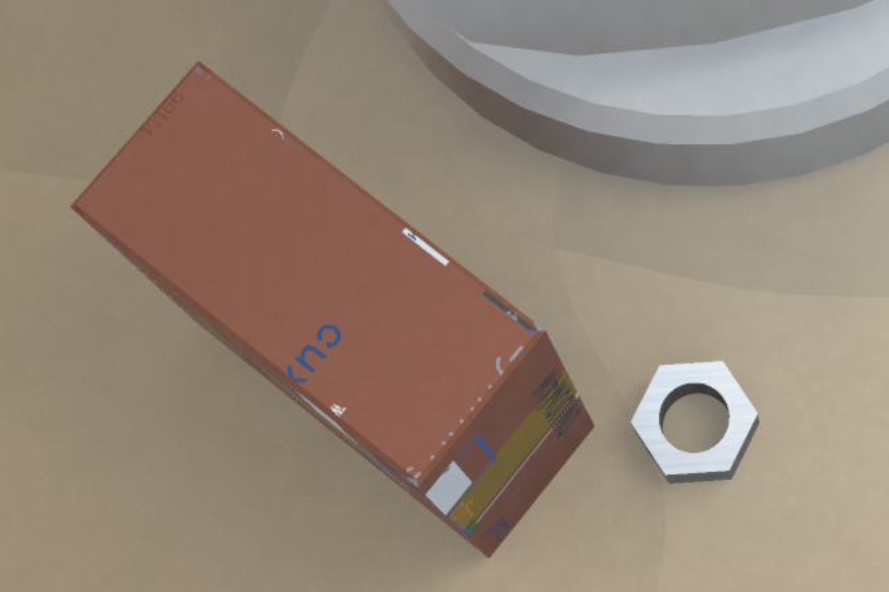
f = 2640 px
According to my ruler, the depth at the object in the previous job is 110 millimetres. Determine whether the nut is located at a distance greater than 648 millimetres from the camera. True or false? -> false
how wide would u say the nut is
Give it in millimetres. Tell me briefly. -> I'd estimate 22 millimetres.
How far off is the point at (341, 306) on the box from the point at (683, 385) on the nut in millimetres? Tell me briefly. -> Around 87 millimetres.
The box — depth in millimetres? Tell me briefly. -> Depth: 395 millimetres.
